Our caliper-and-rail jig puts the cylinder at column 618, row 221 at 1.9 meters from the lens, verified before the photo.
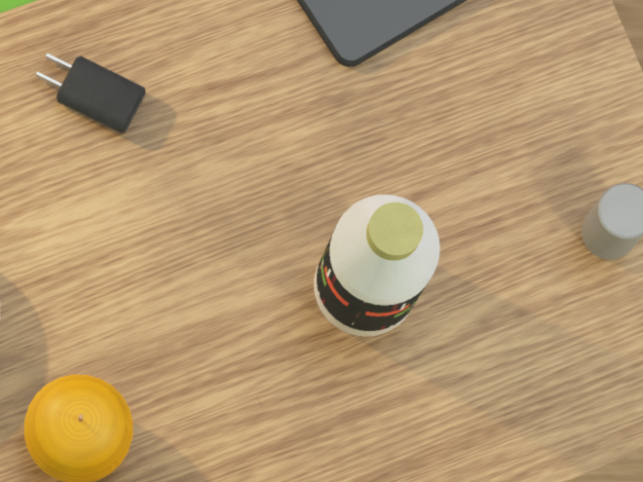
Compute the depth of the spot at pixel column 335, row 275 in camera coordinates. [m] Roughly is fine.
1.8
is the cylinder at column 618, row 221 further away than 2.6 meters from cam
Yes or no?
no
